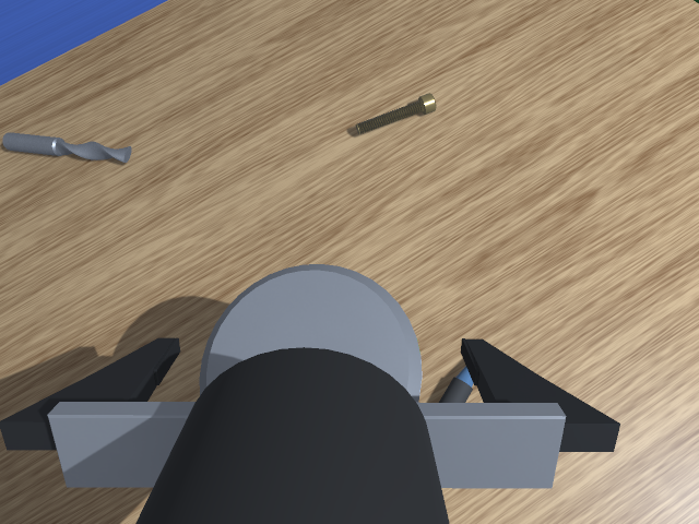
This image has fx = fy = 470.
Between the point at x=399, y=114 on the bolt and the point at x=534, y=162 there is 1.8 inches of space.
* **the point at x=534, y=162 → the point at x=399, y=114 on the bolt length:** 1.8 inches
